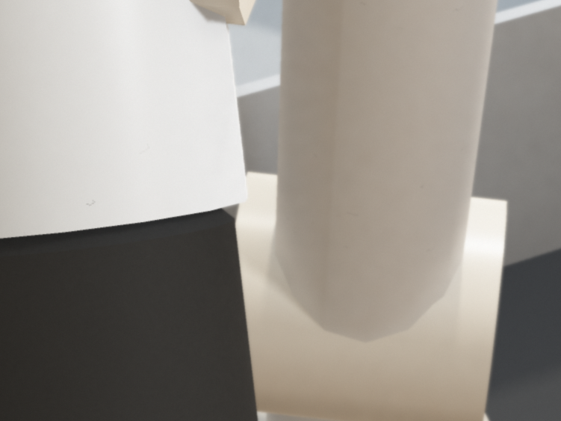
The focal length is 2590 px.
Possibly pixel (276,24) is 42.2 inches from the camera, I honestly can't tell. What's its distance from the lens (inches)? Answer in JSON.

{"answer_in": 39}

